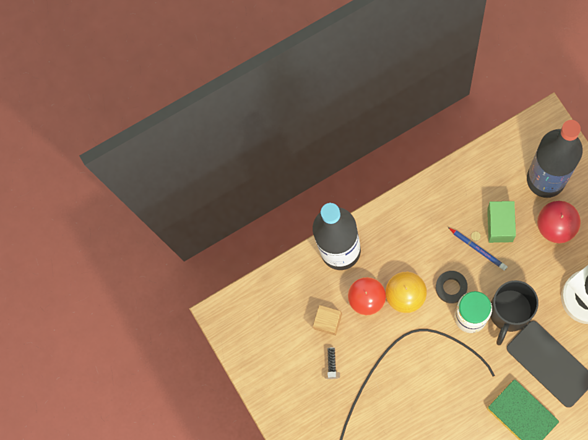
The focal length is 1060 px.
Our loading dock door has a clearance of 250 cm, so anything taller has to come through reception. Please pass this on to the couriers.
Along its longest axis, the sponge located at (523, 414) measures 11 cm.
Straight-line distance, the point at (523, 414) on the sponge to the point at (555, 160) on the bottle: 46 cm.
